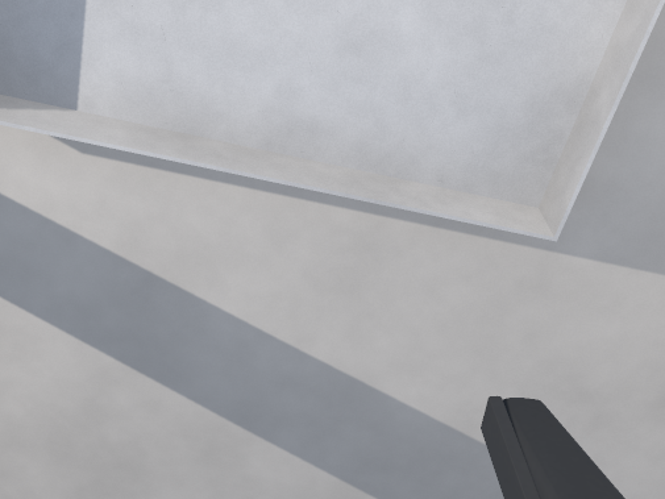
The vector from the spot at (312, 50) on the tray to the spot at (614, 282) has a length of 20 cm.
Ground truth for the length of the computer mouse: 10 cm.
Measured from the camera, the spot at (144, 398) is 47 cm away.
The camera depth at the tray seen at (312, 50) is 36 cm.
